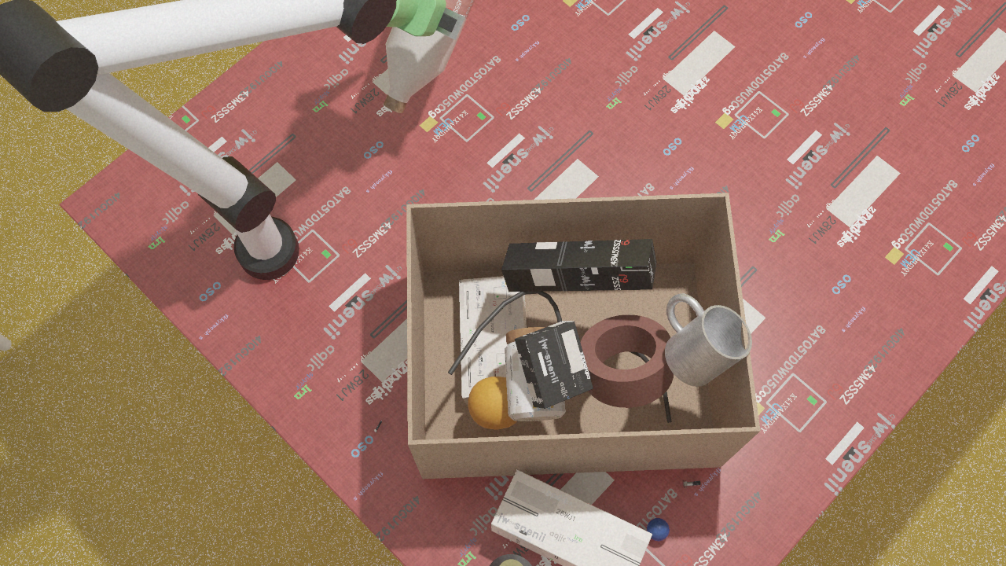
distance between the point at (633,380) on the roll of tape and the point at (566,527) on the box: 21 cm
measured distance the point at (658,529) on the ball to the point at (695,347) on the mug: 27 cm
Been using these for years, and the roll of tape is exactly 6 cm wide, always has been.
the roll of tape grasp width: 6 cm
